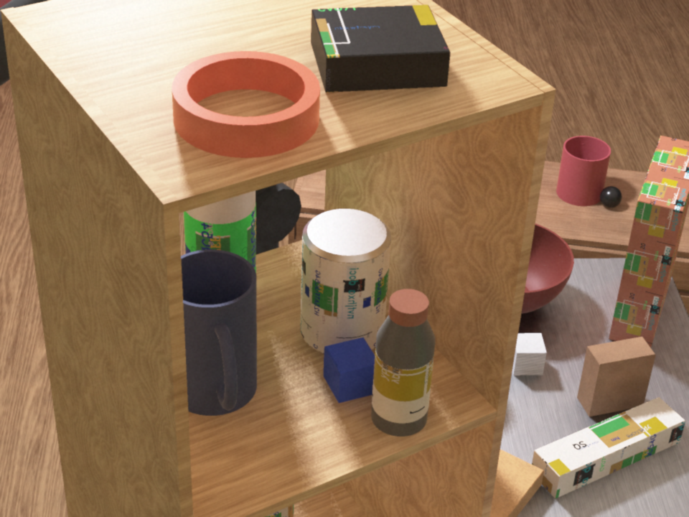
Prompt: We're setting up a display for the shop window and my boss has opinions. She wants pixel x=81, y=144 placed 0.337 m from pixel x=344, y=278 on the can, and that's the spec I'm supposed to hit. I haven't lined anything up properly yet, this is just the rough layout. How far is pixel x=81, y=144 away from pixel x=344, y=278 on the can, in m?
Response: 0.272

